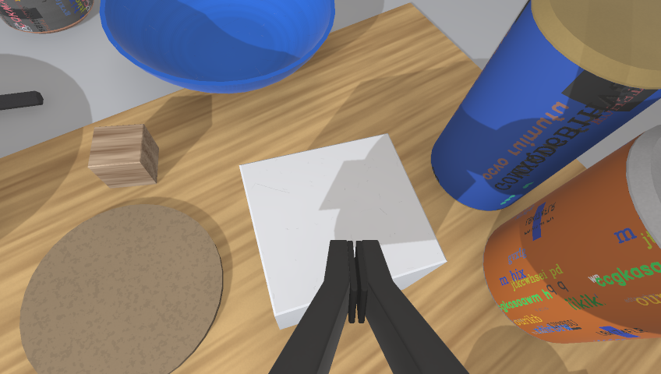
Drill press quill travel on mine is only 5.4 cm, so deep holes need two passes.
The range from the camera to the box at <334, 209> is 14.8 cm.
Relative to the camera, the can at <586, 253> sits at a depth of 13.3 cm.
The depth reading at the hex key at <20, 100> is 22.6 cm.
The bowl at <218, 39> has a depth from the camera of 26.9 cm.
